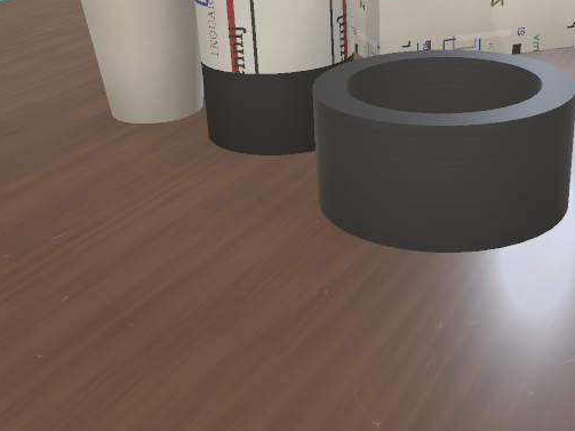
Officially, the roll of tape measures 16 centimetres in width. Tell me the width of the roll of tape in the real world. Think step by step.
Physical size = 16.0 cm, as given
No estimate is needed, so the answer is 16.0 cm.
